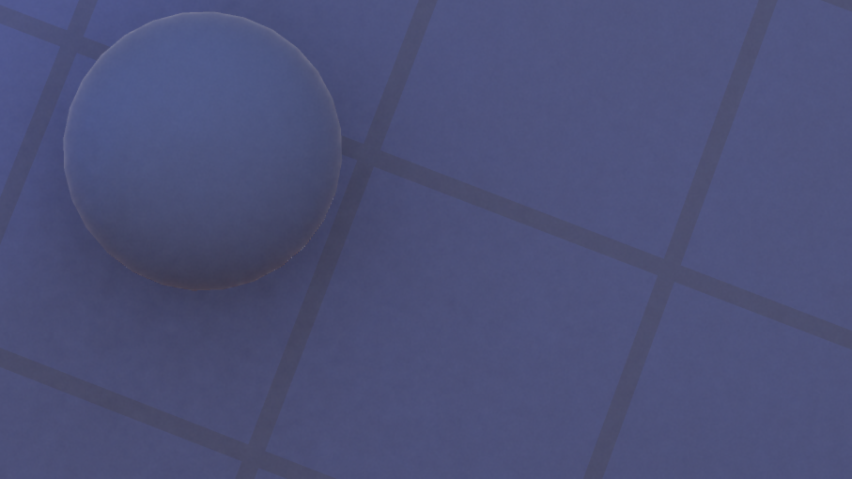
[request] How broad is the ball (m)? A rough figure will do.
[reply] 0.04
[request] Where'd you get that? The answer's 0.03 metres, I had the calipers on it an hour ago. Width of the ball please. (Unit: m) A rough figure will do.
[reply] 0.03
